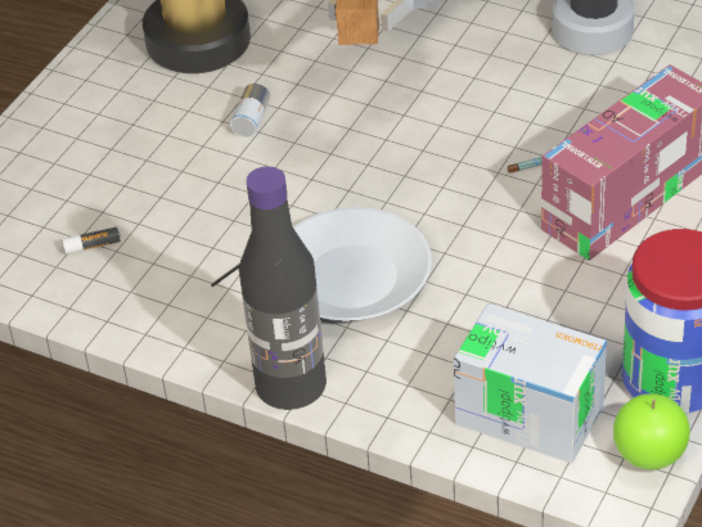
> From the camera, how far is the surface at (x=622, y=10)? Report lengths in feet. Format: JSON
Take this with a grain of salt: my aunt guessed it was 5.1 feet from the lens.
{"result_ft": 6.4}
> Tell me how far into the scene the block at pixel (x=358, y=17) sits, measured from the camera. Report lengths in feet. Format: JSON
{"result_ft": 5.6}
